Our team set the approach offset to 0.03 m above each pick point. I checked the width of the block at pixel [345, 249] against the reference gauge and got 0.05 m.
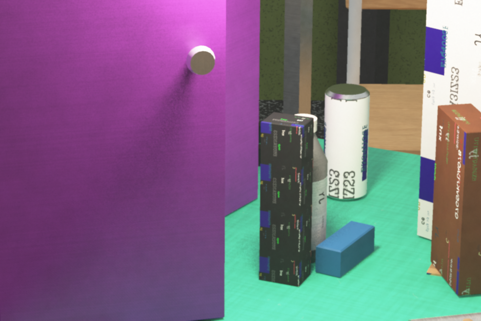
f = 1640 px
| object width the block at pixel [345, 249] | 0.05 m |
